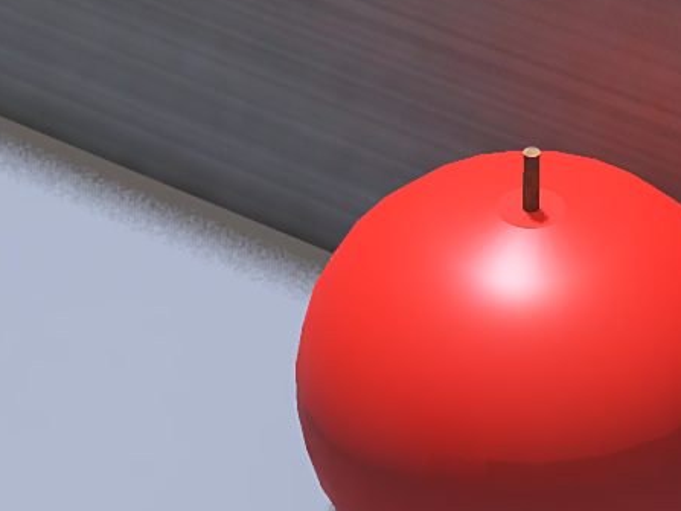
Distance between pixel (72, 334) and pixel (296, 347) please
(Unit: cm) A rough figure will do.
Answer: 4 cm
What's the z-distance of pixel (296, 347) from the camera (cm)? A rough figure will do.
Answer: 56 cm
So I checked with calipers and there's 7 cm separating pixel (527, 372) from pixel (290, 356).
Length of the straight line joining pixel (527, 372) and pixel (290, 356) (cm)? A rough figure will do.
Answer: 7 cm
